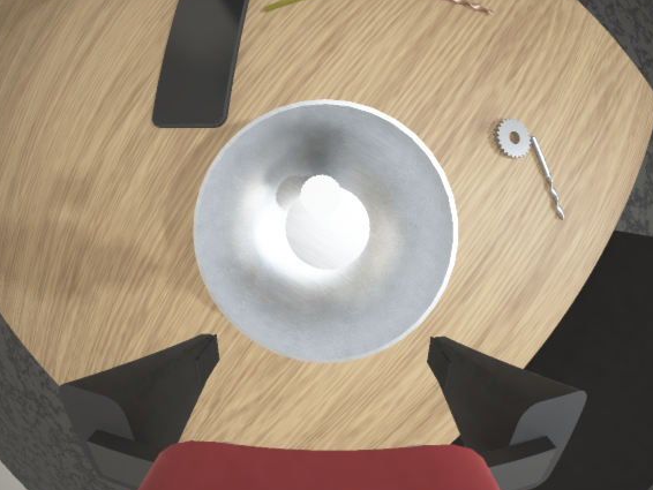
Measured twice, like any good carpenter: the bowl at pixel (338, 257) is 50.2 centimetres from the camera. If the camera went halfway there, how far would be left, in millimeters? 251 millimetres
